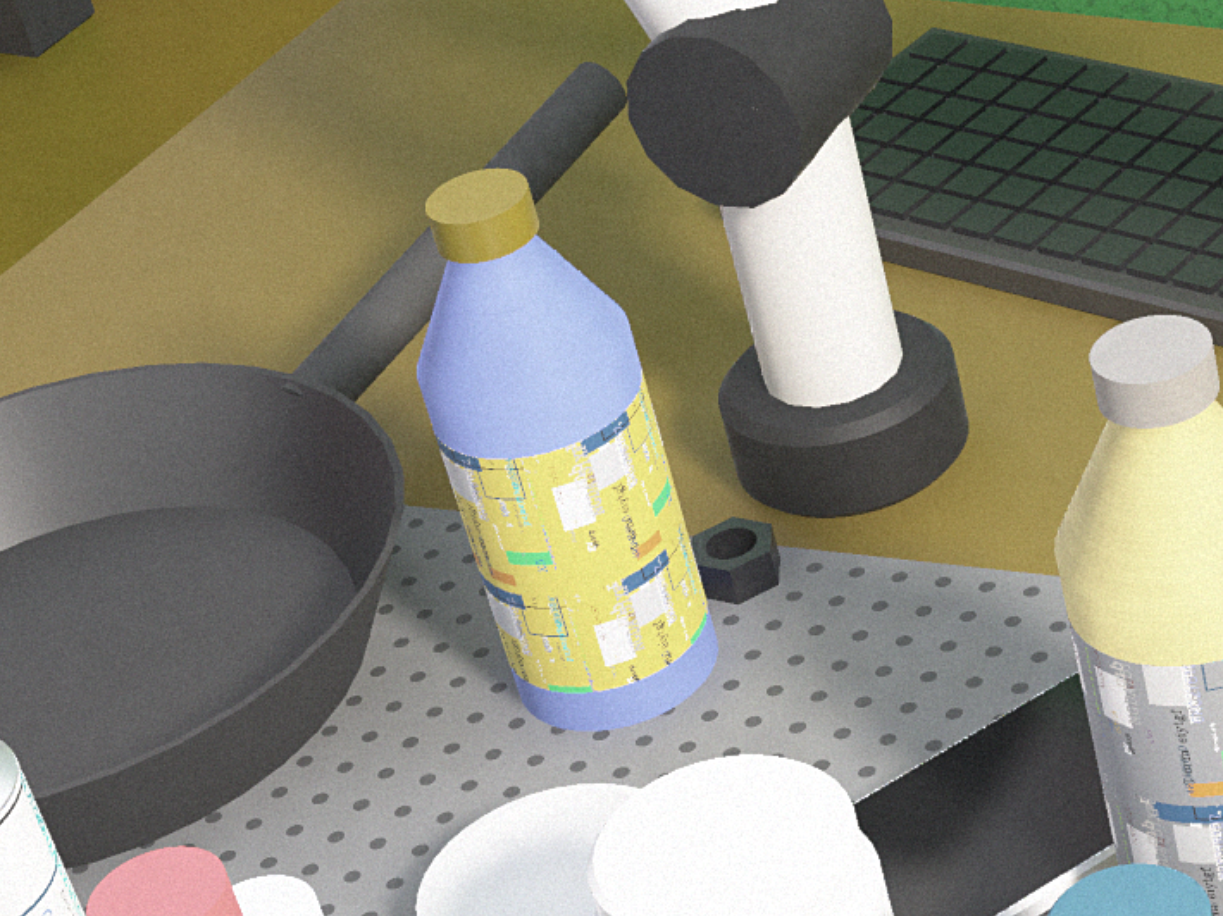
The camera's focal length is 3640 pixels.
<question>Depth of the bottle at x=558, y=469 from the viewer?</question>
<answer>105 cm.</answer>
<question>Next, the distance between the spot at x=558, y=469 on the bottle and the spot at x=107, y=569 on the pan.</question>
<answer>24 cm.</answer>
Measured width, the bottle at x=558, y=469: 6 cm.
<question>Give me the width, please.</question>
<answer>6 cm.</answer>
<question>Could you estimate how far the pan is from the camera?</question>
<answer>118 cm.</answer>
